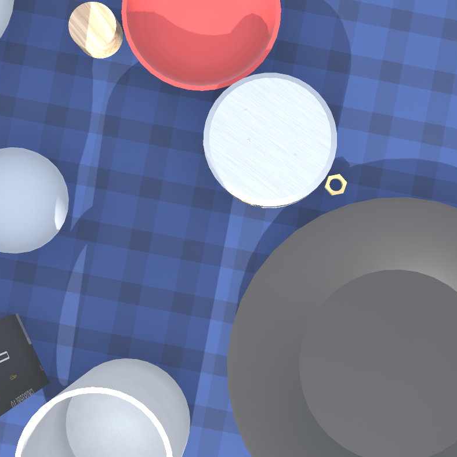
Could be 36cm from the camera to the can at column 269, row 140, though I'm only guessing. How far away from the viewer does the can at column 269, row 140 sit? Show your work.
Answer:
Actual size ≈ 8.4 cm
Edges: (203, 140), (336, 140)
Apparent size = 336 − 203 = 133 px
Focal length ≈ 830 px
Distance from the camera = focal length × actual size ÷ apparent size = 830 × 8.4 ÷ 133 = 52.4 cm
